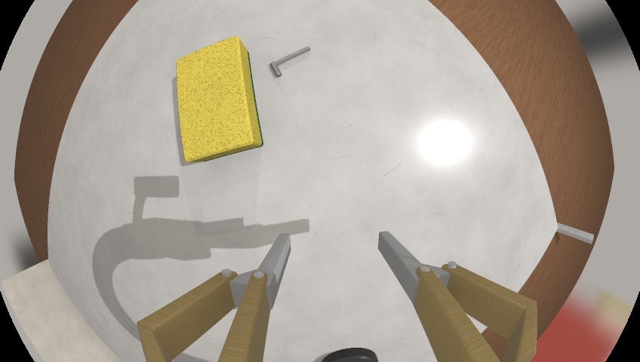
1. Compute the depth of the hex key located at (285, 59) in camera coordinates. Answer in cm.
18.9
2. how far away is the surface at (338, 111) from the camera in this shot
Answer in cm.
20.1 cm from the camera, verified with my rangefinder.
20.1
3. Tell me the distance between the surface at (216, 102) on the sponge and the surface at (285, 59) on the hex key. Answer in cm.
8.3
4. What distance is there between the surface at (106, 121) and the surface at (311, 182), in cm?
32.5
